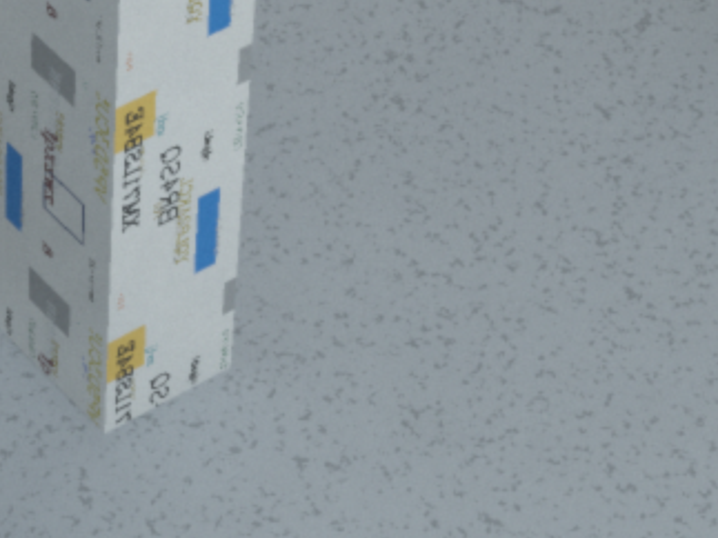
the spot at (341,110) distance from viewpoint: 97.1 cm
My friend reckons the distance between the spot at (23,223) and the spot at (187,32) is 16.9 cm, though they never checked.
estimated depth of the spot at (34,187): 85.7 cm
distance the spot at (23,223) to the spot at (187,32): 8.4 cm
